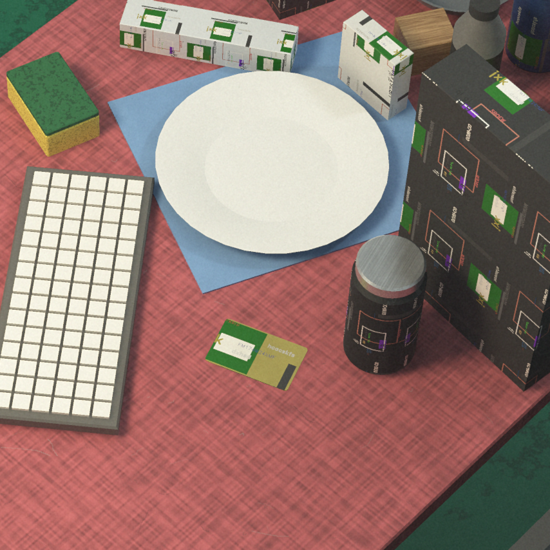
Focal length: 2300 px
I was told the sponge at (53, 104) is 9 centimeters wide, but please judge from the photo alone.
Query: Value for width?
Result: Close to 7 centimeters.
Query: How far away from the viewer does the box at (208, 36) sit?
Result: Approximately 240 centimeters.
